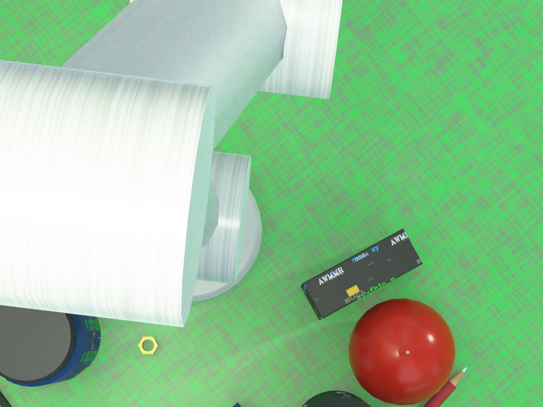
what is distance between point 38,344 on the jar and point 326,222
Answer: about 24.5 cm
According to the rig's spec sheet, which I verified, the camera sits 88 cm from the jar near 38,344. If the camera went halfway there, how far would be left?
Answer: 44 cm
